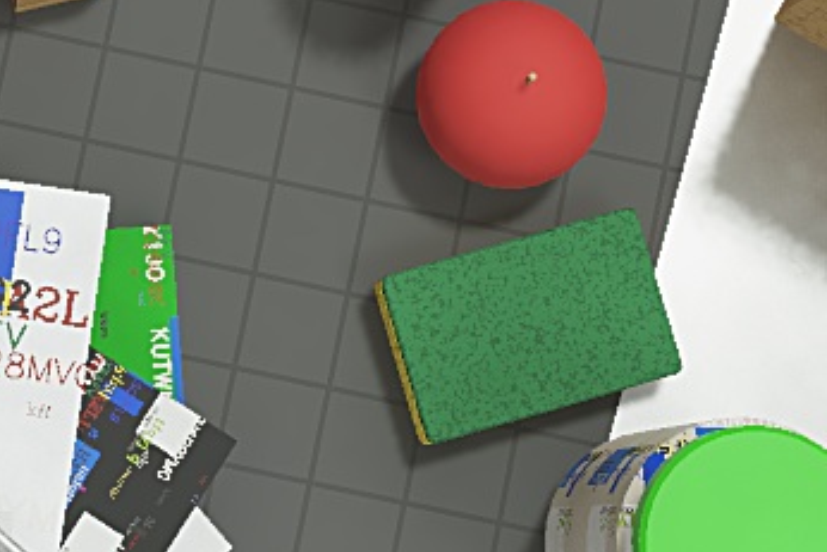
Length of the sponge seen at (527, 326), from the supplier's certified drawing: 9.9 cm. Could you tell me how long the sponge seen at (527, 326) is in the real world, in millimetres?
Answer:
That's given as 99 millimetres.
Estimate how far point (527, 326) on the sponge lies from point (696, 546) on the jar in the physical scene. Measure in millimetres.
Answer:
149 millimetres
